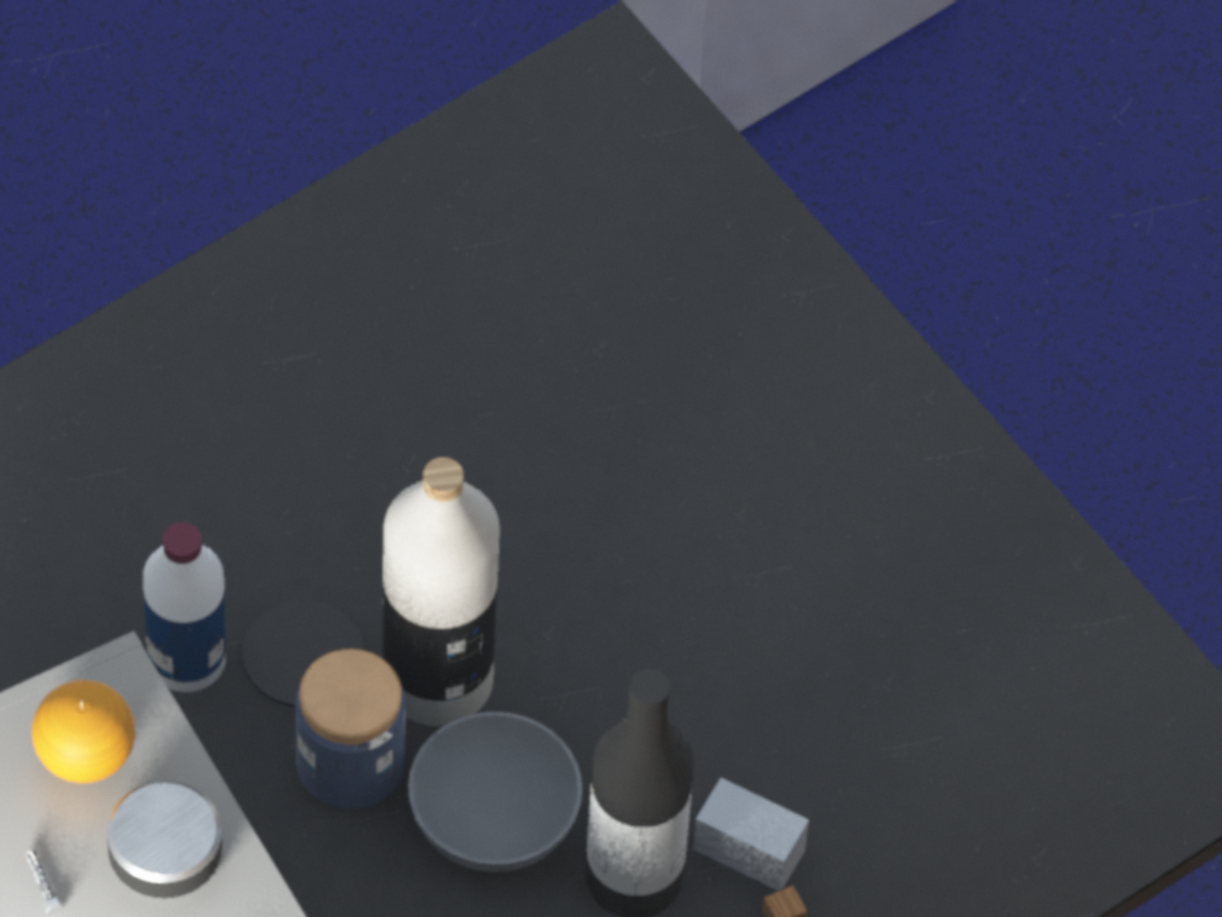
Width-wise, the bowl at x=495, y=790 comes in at 0.13 m.
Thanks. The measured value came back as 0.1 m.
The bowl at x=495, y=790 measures 0.1 m across.
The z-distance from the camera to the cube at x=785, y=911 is 4.13 m.
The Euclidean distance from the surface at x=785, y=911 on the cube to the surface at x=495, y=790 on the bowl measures 0.2 m.
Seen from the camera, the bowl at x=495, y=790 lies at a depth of 4.19 m.
